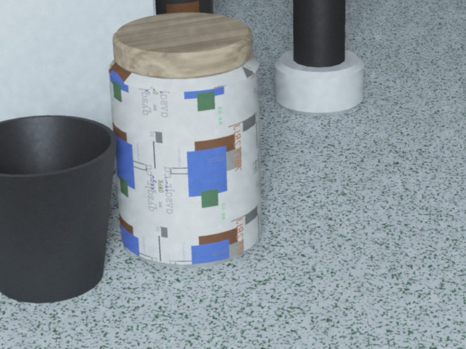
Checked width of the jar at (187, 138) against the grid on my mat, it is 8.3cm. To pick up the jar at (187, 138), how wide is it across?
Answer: 8.3cm
